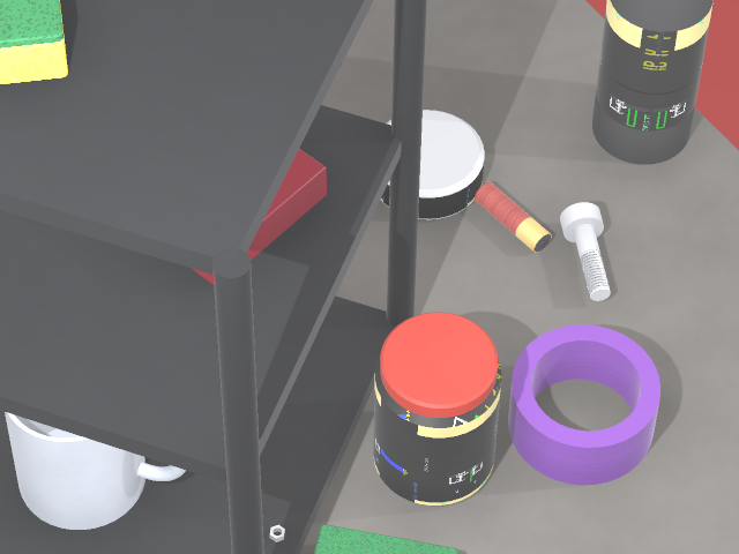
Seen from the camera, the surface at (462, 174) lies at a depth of 6.2 feet.
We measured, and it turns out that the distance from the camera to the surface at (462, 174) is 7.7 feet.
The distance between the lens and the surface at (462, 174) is 7.7 feet.
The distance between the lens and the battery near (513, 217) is 7.7 feet.
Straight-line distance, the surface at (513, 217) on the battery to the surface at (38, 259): 1.7 feet.
